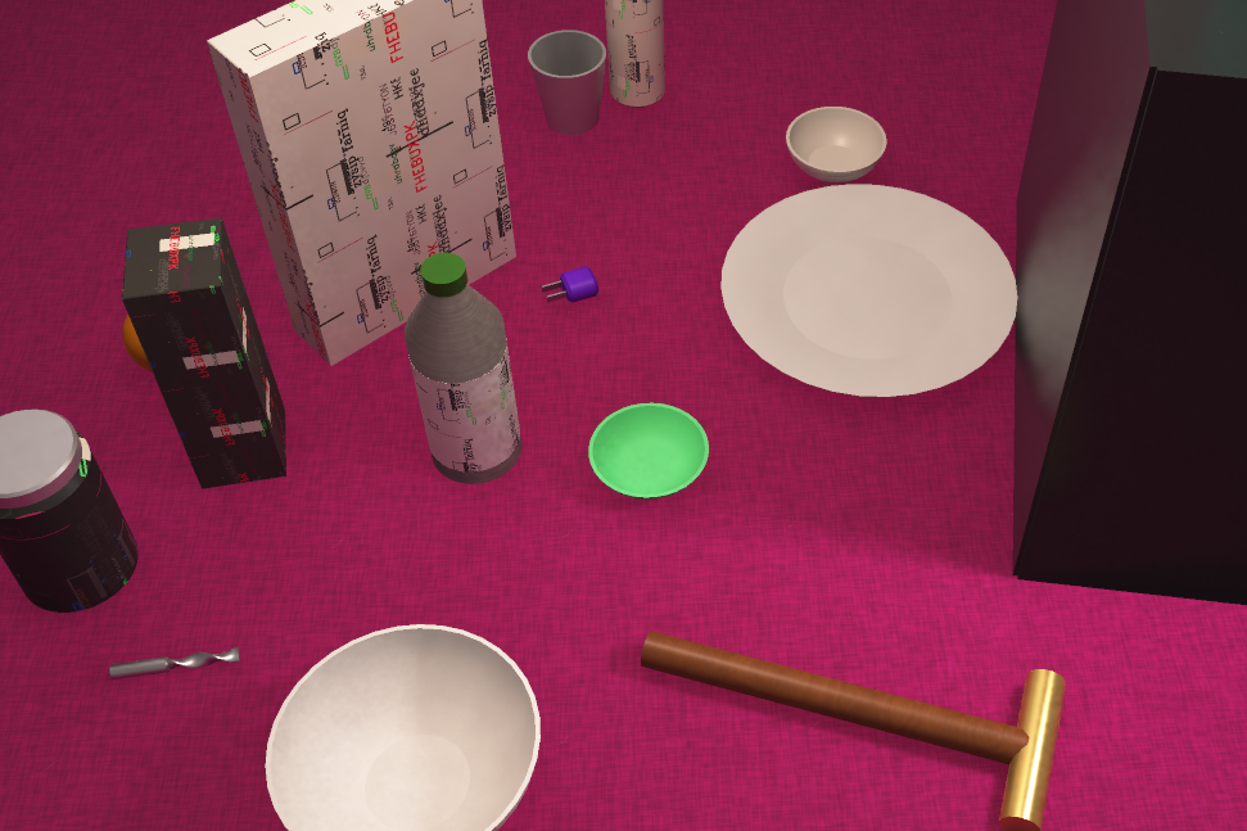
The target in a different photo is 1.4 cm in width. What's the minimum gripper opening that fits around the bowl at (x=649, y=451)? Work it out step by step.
Distance from the camera ≈ 115.1 cm
Edge pixels: (588, 451), (708, 451)
Size in the image = 708 - 588 = 120 px
Focal length ≈ 1510 px
Actual size = distance from the camera · size in the image / focal length = 115.1 · 120 / 1510 = 9.1 cm
